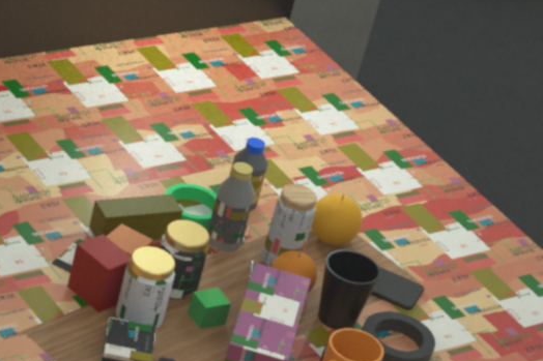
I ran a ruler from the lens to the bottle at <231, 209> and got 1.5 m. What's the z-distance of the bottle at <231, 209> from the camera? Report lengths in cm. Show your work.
Distance from the camera = 150.0 cm, as given
So the depth is 150.0 cm.
